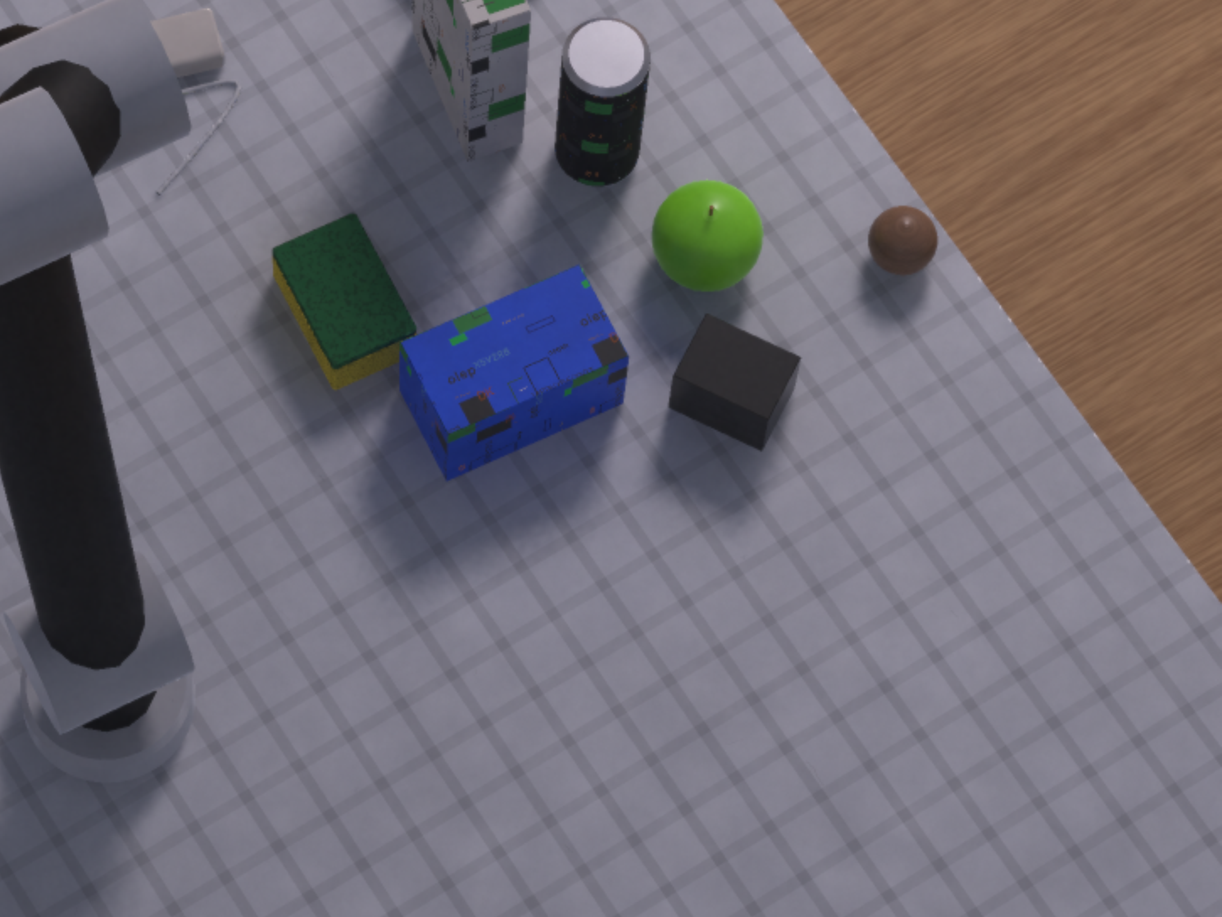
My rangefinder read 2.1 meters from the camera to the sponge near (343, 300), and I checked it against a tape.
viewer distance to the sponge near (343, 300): 2.1 meters
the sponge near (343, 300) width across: 0.05 meters
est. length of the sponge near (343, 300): 0.07 meters
